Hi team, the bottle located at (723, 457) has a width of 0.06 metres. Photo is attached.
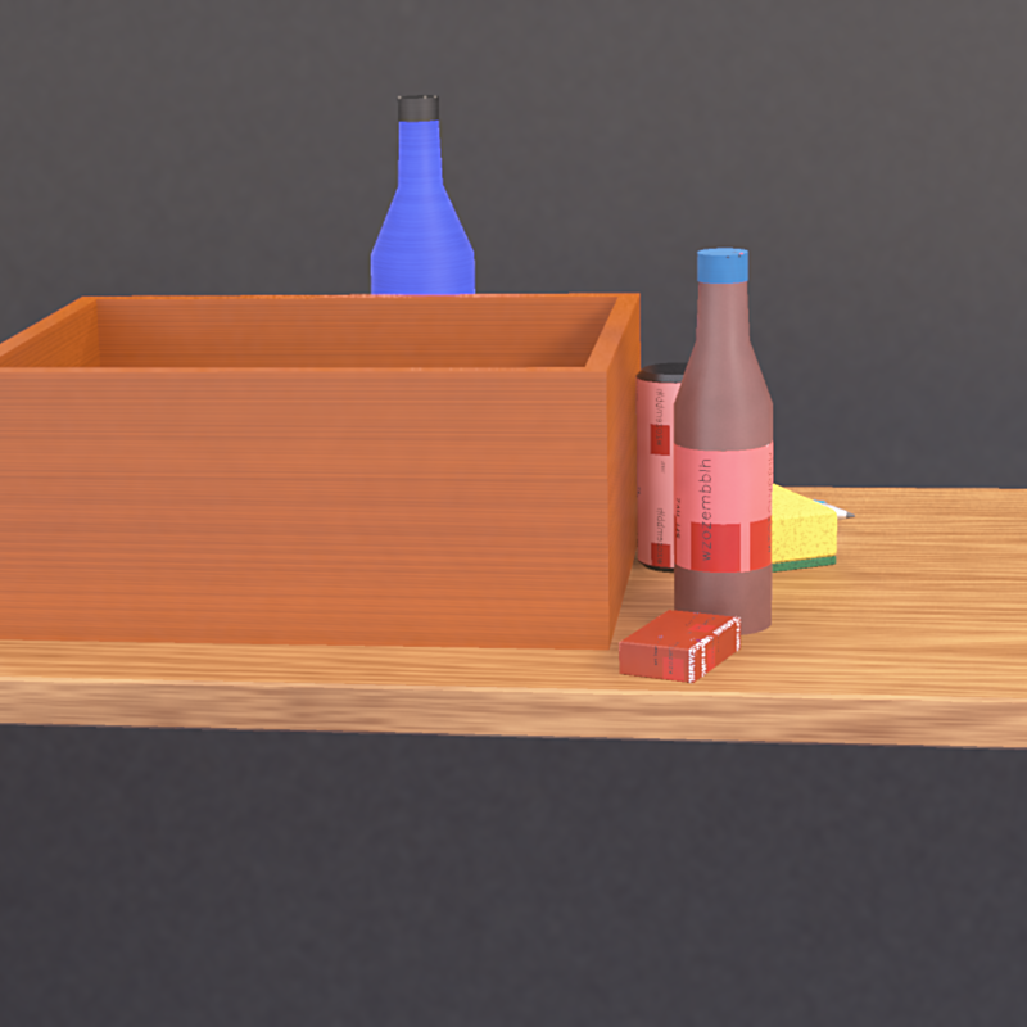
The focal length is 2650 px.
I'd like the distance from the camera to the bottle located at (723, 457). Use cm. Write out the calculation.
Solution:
Real span: about 6.0 cm (your figure)
Edge pixels: (673, 442), (772, 442)
Apparent span = 772 - 673 = 99 px
Distance from the camera = focal length * real span / apparent span = 2650 * 6.0 / 99 = 160.6 cm
